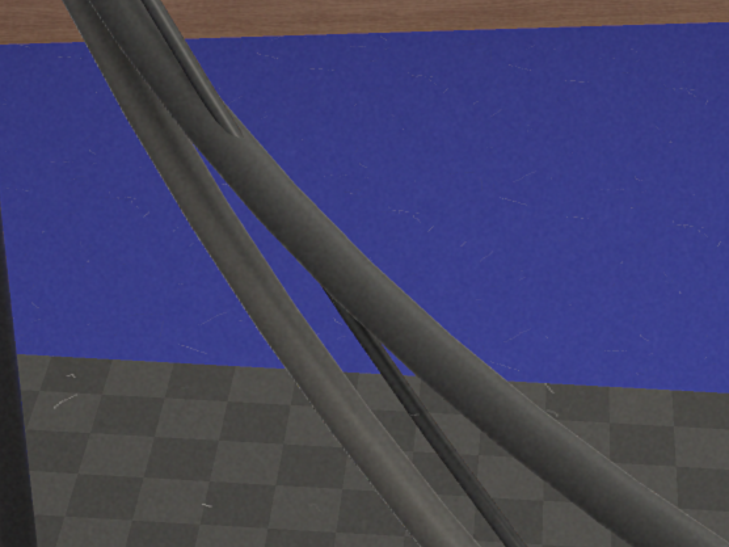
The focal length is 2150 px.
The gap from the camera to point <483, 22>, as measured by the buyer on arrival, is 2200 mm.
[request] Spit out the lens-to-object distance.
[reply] 2200 mm
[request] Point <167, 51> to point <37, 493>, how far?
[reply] roughly 270 mm
